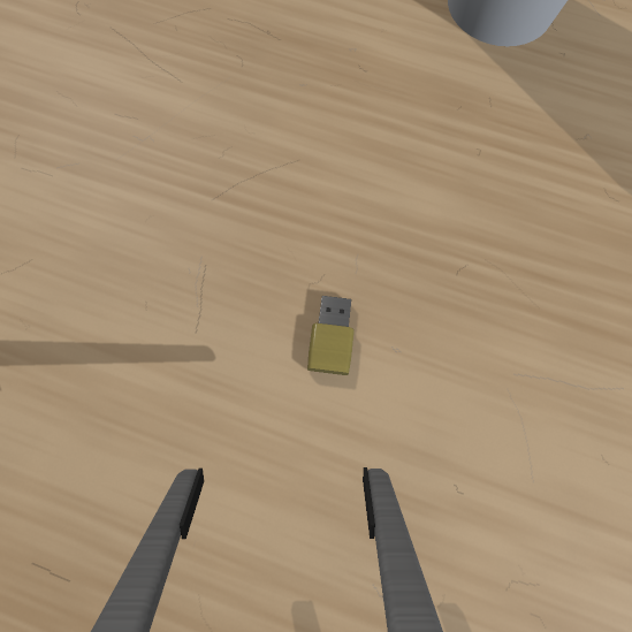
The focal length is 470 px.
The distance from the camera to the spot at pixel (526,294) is 0.195 m.
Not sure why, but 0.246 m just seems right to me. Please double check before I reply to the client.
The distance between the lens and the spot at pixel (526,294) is 0.195 m.
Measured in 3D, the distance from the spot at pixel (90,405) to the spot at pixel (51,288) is 0.052 m.
